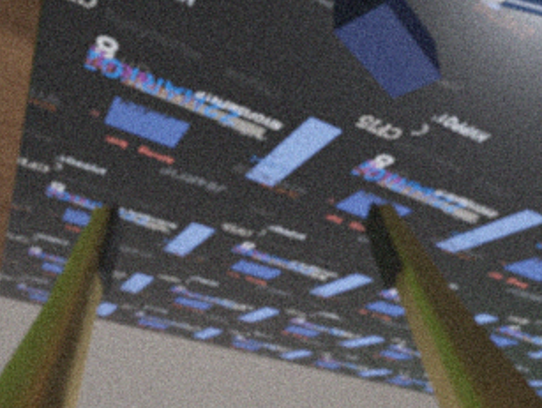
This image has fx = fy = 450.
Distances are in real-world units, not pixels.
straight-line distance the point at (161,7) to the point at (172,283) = 18.9 inches
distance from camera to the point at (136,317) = 33.4 inches
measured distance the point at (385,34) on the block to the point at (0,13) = 62.7 inches
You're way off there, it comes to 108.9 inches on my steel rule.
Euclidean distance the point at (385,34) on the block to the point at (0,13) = 108.9 inches
